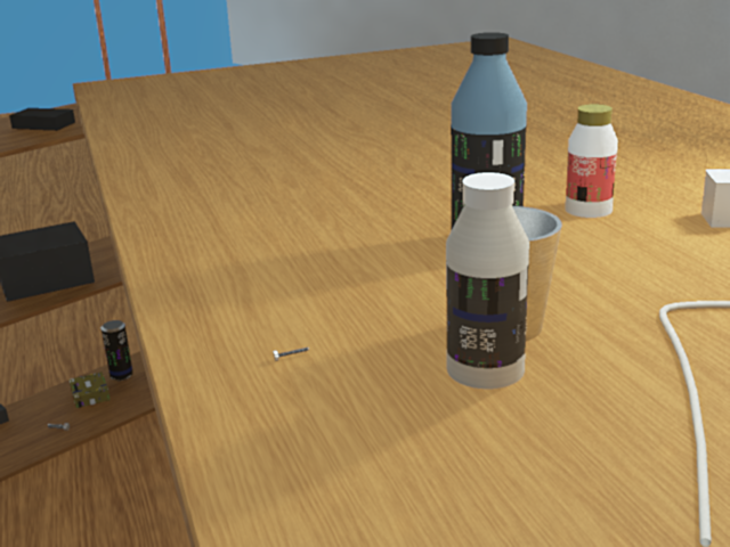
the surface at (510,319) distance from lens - 55 centimetres
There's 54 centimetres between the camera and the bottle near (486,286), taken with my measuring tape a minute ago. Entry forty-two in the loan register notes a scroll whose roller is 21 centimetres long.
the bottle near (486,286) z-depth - 54 centimetres
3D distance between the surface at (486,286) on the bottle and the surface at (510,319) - 3 centimetres
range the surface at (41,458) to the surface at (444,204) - 125 centimetres
